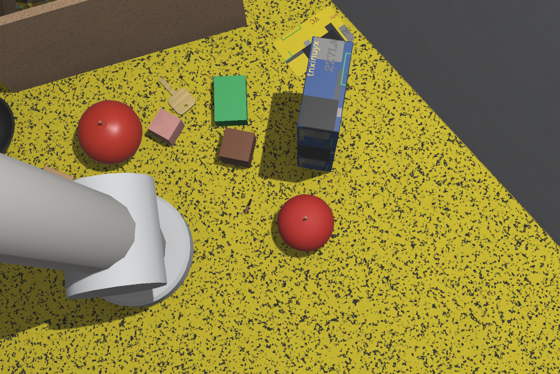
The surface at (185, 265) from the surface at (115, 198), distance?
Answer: 157 millimetres
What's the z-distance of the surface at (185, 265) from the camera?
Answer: 803 millimetres
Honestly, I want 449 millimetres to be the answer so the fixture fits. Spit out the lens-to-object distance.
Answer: 803 millimetres
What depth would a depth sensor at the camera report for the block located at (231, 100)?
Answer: 849 millimetres
